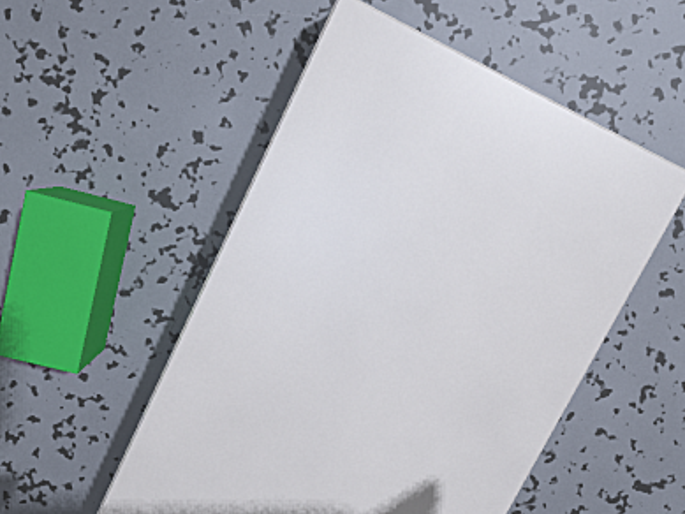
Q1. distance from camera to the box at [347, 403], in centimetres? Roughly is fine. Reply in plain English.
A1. Relative to the camera, the box at [347, 403] sits at a depth of 20 centimetres.

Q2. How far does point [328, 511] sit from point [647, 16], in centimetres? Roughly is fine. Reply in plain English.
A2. The direct distance between point [647, 16] and point [328, 511] works out to 17 centimetres.

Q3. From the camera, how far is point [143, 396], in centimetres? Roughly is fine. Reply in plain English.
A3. Along the camera's viewing axis, point [143, 396] is 22 centimetres out.

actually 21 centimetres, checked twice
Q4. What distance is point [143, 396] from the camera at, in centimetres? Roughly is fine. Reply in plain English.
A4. The distance between the lens and point [143, 396] is 21 centimetres.

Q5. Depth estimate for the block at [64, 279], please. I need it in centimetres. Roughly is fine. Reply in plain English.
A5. In camera coordinates, the block at [64, 279] has a depth of 18 centimetres.

